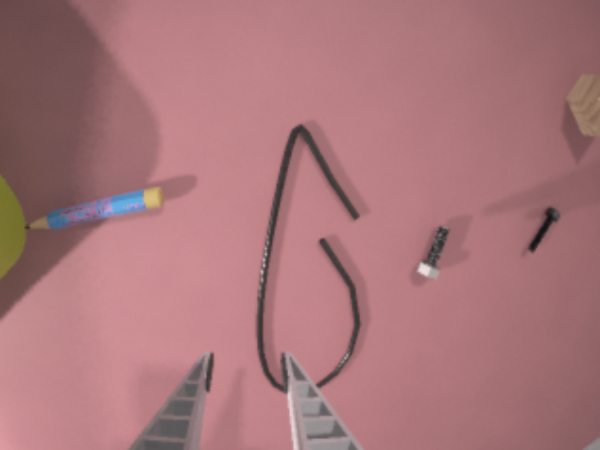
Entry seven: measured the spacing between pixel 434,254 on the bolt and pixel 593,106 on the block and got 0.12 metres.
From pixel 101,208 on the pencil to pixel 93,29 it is 0.074 metres.
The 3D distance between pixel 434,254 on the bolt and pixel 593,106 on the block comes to 0.12 metres.
